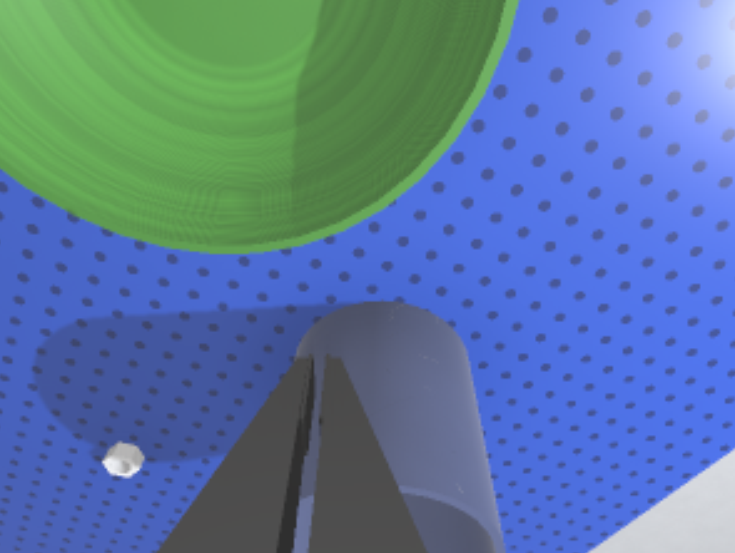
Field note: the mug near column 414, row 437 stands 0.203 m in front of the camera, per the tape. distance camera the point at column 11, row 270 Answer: 0.272 m.
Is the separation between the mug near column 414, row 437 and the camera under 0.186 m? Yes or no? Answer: No.
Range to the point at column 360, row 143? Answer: 0.201 m.
